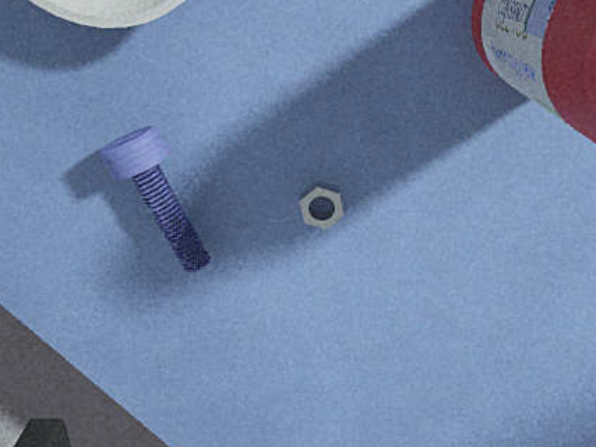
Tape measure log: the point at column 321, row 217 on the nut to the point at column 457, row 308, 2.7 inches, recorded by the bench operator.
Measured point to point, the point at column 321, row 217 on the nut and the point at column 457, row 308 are 2.7 inches apart.
